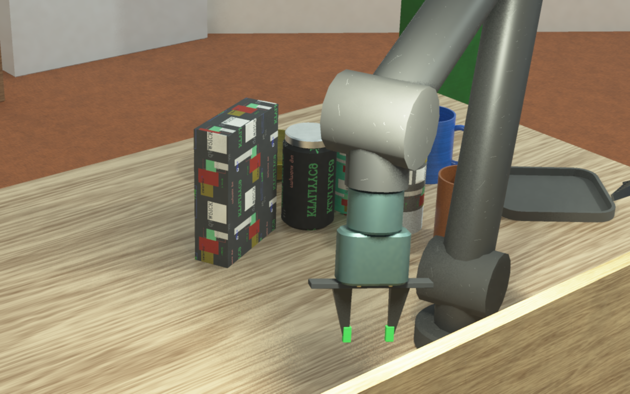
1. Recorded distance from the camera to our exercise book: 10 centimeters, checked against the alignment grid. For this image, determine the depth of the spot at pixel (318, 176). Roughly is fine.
181 centimeters from the camera.
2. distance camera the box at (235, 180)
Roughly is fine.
The camera is 169 centimeters from the box at (235, 180).
